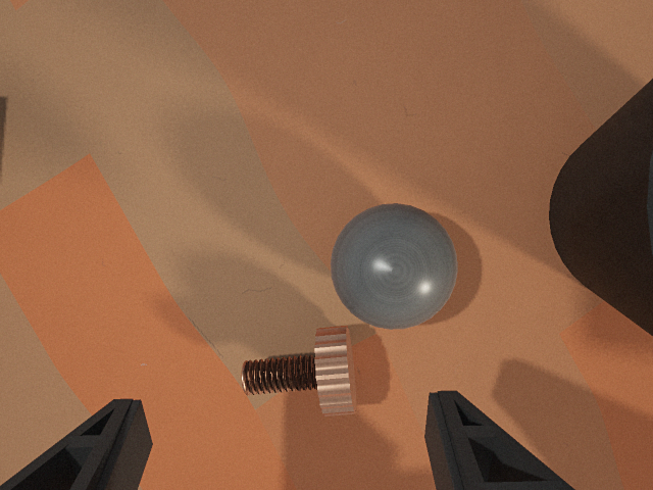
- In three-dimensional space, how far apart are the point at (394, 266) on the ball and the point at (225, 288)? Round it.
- Around 7 cm, point to point.
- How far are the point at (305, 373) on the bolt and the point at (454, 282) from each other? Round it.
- Roughly 6 cm in a straight line.
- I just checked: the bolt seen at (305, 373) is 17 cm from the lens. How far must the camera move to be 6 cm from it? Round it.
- It works out to 11 cm.
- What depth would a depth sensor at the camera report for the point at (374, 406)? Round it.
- The camera is 19 cm from the point at (374, 406).
